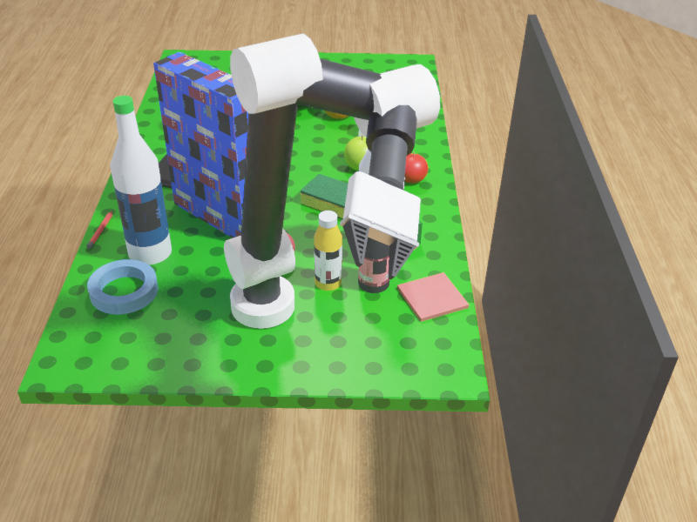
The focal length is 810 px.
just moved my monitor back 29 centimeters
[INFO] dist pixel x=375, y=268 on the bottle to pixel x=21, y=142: 250 centimeters
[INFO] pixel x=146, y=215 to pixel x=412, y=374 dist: 51 centimeters
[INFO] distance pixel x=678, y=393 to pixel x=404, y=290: 134 centimeters
